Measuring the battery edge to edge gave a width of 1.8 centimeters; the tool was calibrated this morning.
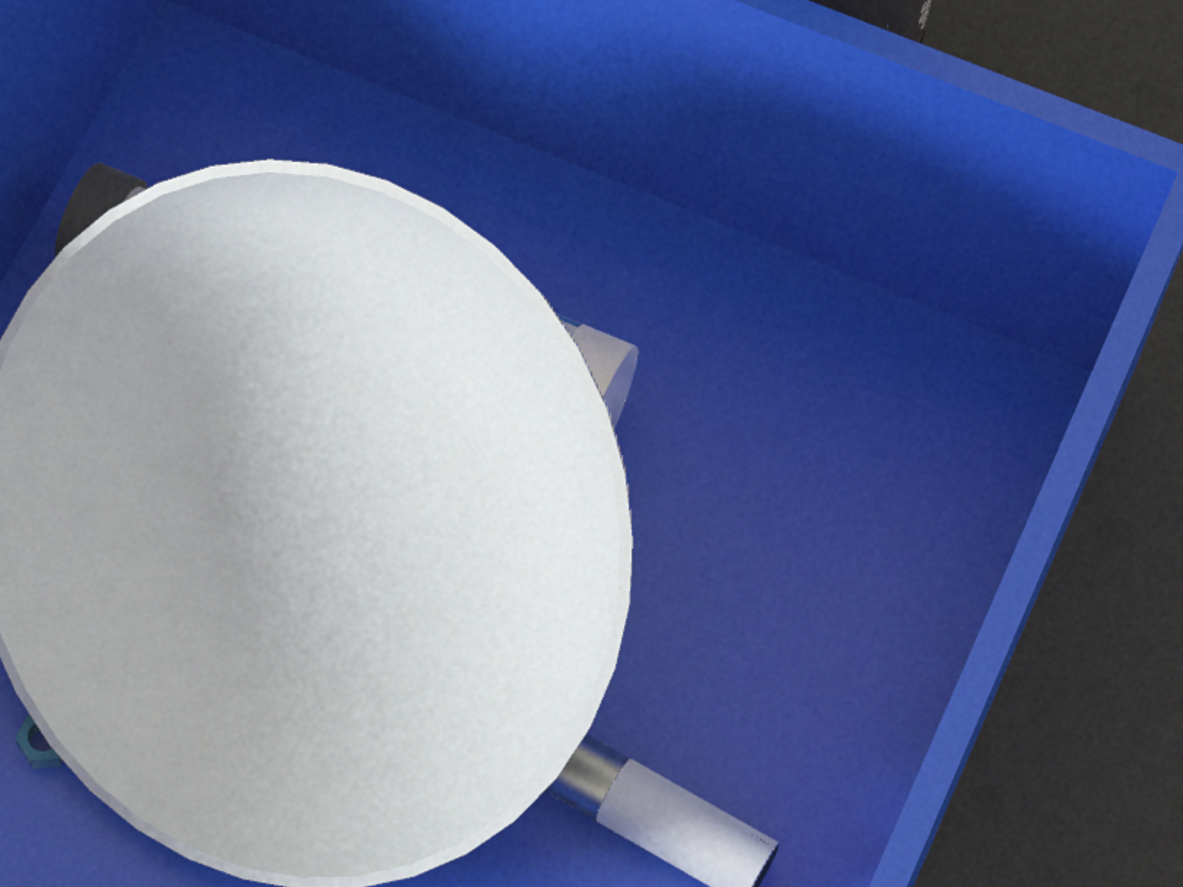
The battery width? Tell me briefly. The stated value is 1.8 centimeters.
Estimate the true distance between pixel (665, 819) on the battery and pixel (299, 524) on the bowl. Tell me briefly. I get 12.3 centimeters.
